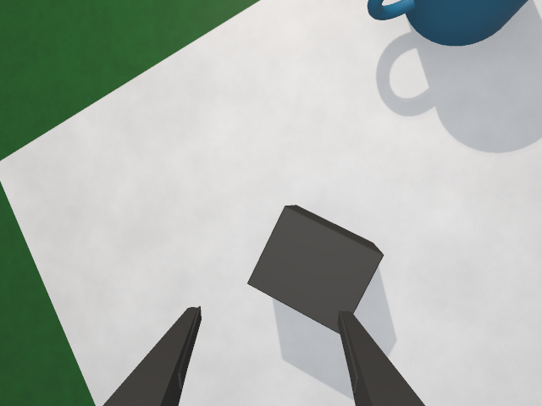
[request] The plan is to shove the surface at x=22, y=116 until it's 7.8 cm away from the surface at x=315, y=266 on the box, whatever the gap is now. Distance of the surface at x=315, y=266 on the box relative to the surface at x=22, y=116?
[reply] 162.1 cm
